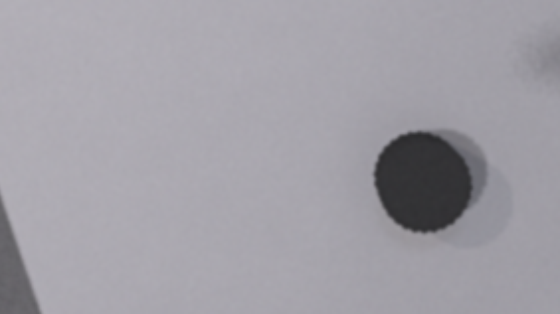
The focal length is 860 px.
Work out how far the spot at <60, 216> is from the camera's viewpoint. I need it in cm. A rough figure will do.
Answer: approx. 44 cm
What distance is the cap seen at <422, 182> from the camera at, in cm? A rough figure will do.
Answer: approx. 40 cm
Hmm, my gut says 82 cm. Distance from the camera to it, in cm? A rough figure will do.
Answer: approx. 40 cm
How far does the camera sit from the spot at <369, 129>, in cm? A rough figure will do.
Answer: approx. 43 cm
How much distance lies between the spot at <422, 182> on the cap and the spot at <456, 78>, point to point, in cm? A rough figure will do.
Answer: approx. 6 cm
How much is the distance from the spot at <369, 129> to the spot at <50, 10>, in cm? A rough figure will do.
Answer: approx. 16 cm
